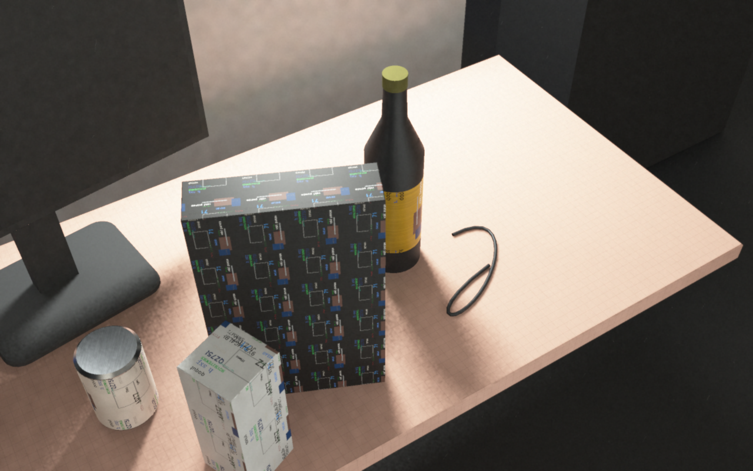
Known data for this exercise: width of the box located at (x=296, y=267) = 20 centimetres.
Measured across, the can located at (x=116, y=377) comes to 7.3 centimetres.
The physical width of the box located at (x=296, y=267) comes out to 20 centimetres.
